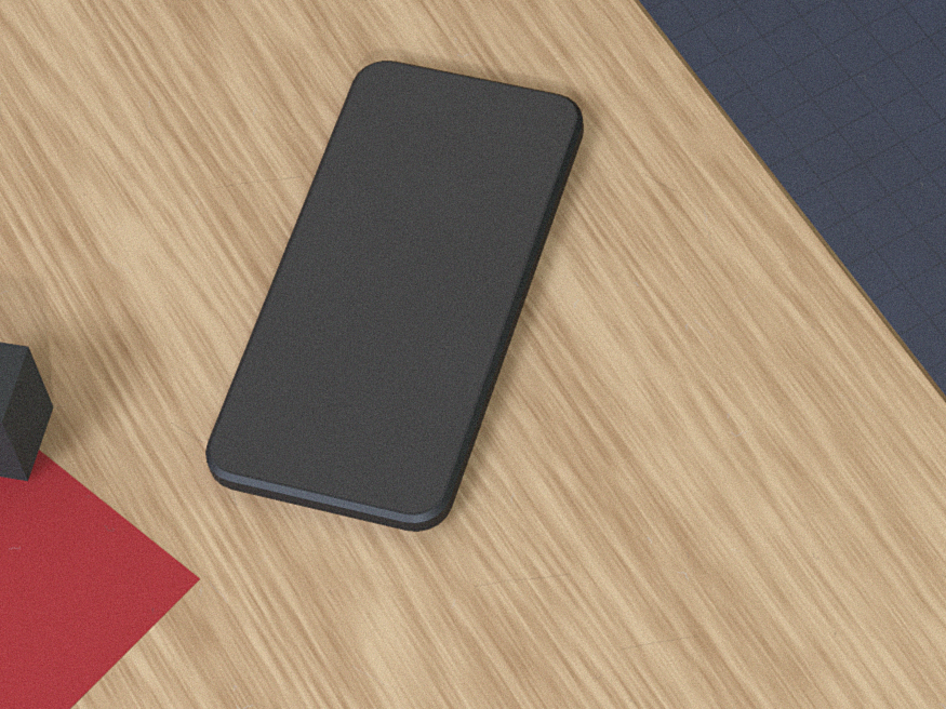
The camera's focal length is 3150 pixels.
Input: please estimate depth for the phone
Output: ~87.3 centimeters
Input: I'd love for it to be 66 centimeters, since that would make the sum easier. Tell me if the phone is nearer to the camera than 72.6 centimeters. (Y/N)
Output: N
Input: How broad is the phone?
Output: ~7 centimeters
